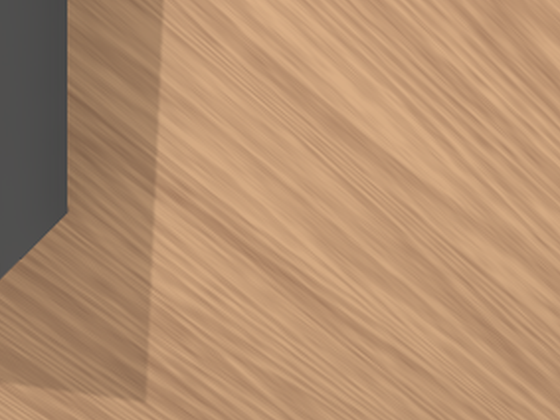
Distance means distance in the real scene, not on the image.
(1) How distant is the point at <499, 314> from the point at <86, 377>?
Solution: about 11.6 cm
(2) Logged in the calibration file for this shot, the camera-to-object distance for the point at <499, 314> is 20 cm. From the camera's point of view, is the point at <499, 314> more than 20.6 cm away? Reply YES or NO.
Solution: NO
